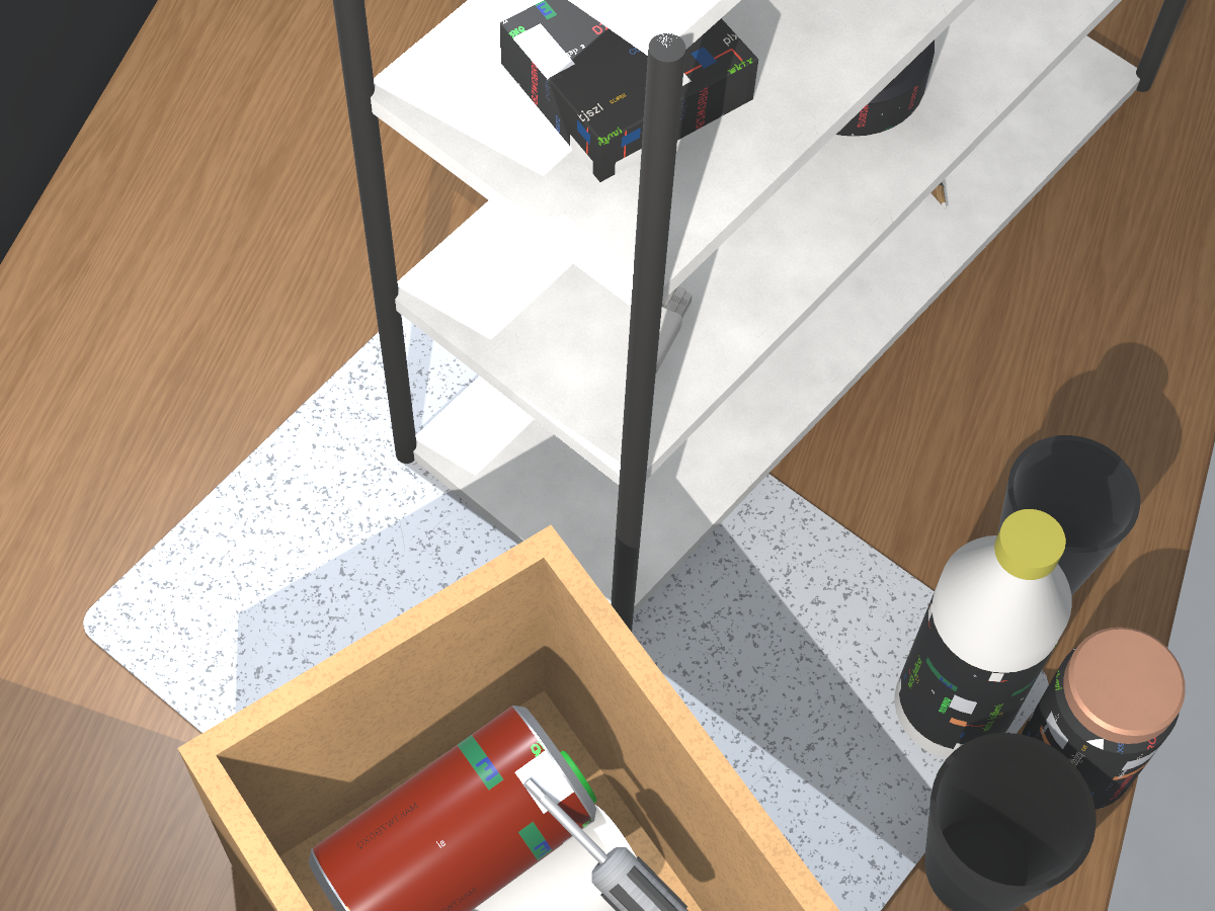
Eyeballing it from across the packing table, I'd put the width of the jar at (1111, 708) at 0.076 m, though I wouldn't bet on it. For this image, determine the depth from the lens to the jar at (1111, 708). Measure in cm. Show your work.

Physical size: about 6.1 cm
Opposite edges: (1057, 671), (1158, 748)
Apparent size = sqrt((1158 - 1057)^2 + (748 - 671)^2) = 127 px
Focal length: about 2010 px
Distance = focal length * physical size / apparent size = 2010 * 6.1 / 127 = 96.5 cm
